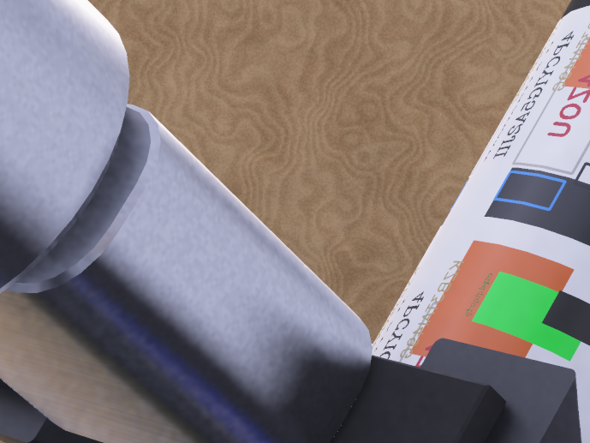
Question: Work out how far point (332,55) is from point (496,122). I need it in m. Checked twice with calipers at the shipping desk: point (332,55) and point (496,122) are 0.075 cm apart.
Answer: Roughly 0.075m. The 0.075 cm figure must have the wrong number or unit.

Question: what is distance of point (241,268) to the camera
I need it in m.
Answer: 0.436m

